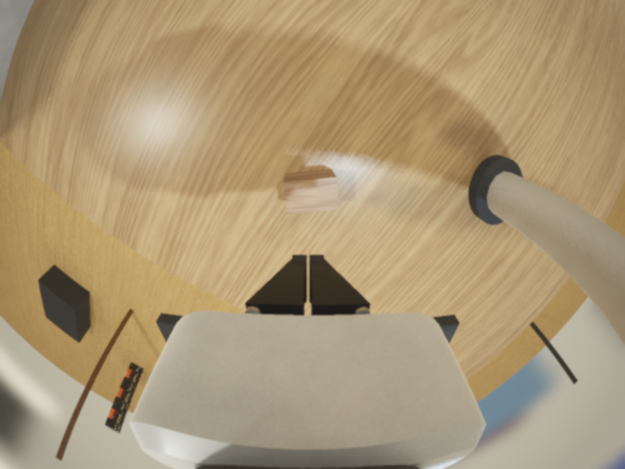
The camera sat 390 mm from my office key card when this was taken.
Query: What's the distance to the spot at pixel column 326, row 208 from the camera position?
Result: Approximately 227 mm.
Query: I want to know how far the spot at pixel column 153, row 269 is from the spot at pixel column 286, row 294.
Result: Approximately 1553 mm.
